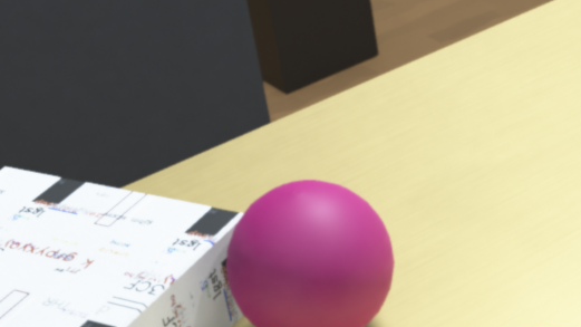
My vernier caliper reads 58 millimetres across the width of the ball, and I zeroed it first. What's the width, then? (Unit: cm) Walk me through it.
Real size ~ 5.8 cm (as stated)
Answer: 5.8 cm
